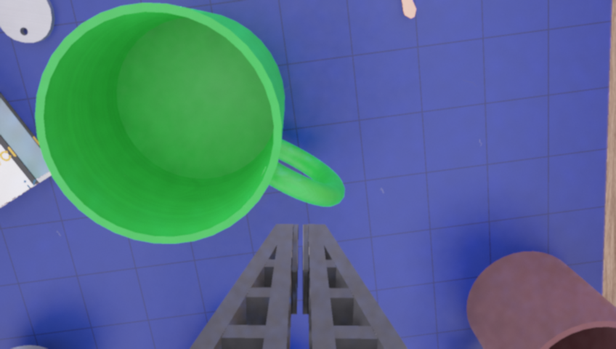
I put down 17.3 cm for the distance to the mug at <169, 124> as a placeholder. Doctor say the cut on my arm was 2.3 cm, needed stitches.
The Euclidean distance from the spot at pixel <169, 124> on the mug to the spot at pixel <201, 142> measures 1.9 cm.
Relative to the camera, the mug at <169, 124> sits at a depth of 27.3 cm.
